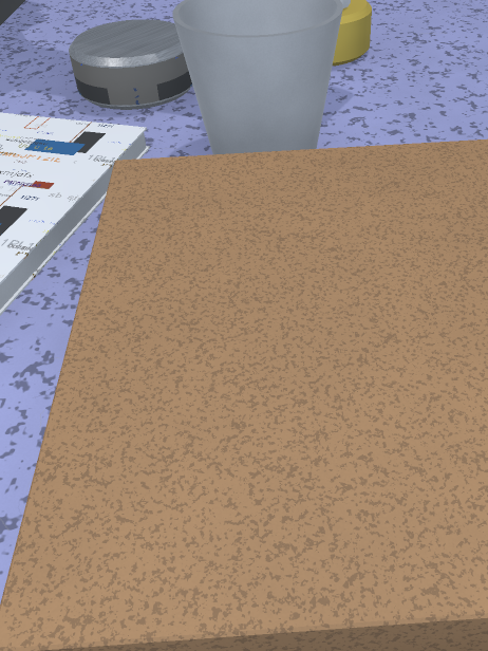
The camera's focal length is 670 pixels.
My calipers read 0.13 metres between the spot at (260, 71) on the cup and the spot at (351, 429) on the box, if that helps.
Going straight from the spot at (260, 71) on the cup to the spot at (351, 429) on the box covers 0.13 metres.
